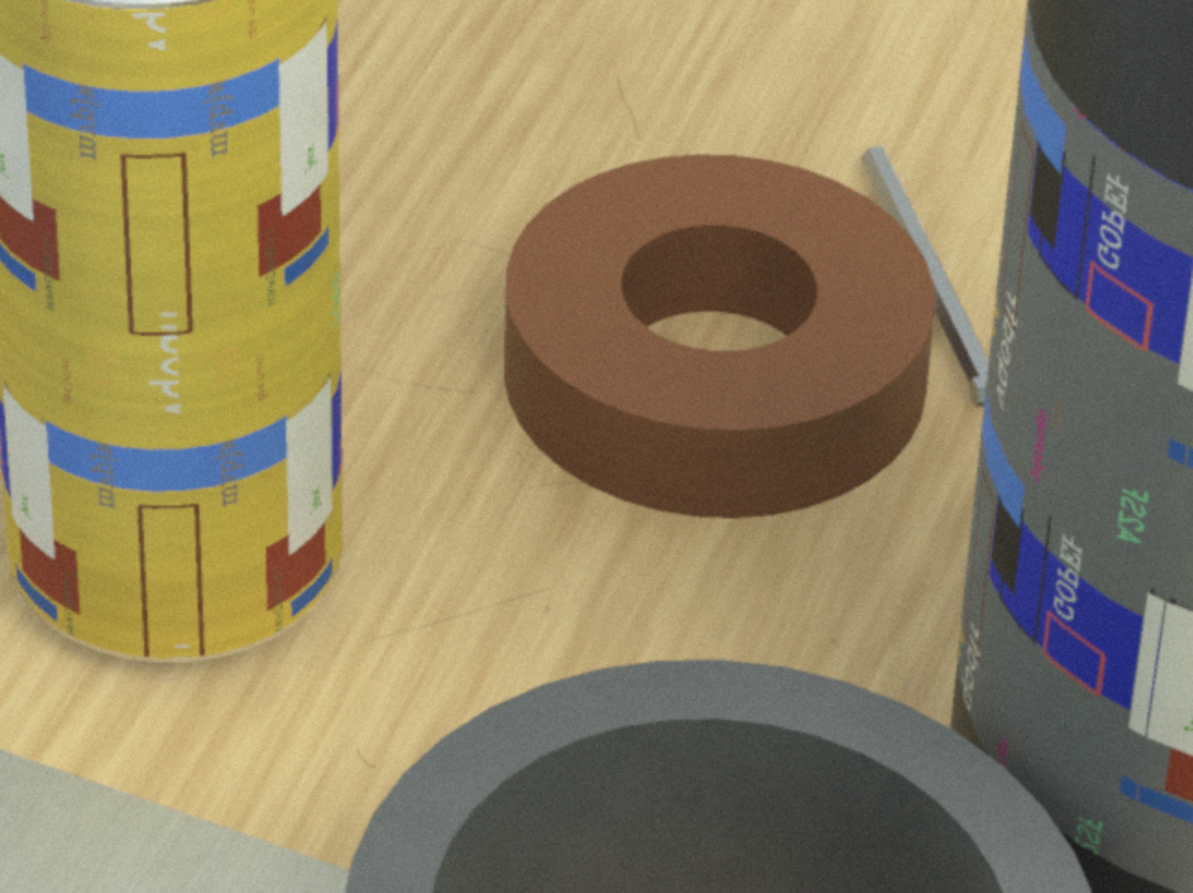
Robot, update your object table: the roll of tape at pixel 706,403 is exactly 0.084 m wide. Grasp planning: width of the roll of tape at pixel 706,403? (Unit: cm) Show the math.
Actual size = 8.4 cm (from the question)
Answer: 8.4 cm
